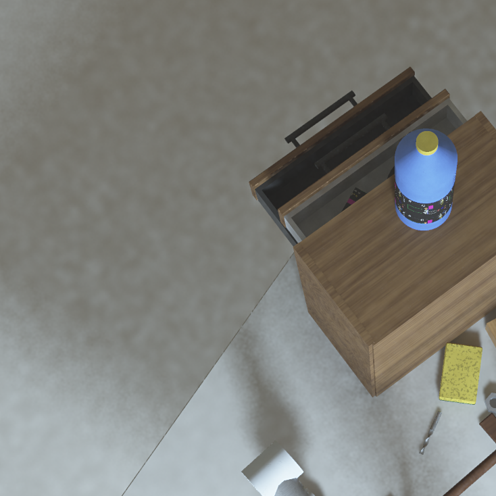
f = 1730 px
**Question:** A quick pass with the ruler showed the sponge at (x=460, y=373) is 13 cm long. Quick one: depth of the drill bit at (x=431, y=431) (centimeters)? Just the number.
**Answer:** 383

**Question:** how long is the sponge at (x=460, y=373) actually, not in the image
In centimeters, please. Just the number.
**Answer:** 13

